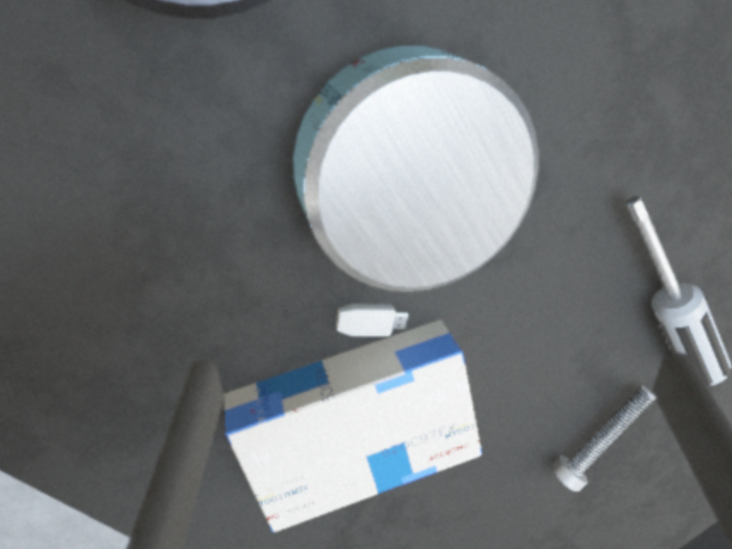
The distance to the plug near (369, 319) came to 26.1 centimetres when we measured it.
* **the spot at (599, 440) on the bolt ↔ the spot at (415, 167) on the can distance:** 20.6 centimetres.
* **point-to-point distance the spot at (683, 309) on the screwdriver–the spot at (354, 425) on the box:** 16.2 centimetres.
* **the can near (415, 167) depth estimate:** 20.2 centimetres.
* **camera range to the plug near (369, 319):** 26.1 centimetres.
